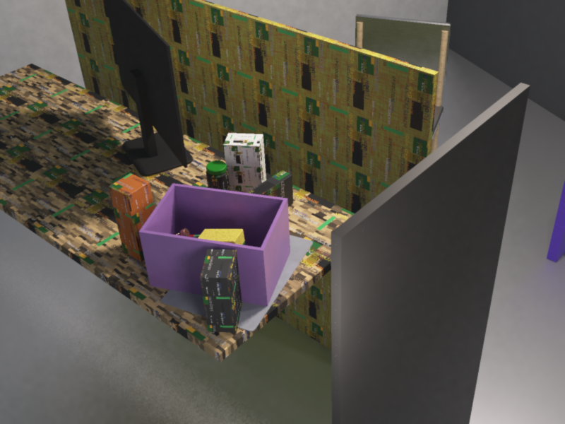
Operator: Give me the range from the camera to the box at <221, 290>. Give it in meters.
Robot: Seen from the camera, the box at <221, 290> lies at a depth of 1.54 metres.
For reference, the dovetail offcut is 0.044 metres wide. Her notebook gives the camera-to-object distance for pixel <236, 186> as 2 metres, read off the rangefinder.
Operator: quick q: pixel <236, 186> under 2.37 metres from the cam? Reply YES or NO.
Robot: YES
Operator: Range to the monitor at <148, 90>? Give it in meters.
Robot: Seen from the camera, the monitor at <148, 90> lies at a depth of 2.03 metres.
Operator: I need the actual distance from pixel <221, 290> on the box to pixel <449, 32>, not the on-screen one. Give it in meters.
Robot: Measured in 3D, the distance from pixel <221, 290> on the box to pixel <449, 32> is 1.97 metres.
